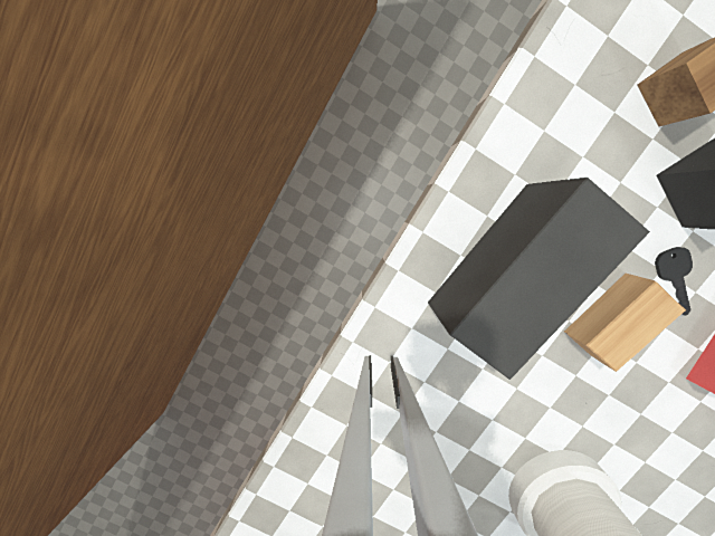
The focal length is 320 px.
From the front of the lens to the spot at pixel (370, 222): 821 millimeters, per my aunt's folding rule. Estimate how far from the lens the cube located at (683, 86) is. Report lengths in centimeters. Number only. 14.6
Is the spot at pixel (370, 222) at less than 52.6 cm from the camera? No
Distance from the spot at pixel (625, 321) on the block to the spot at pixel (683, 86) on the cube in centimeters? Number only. 11.5
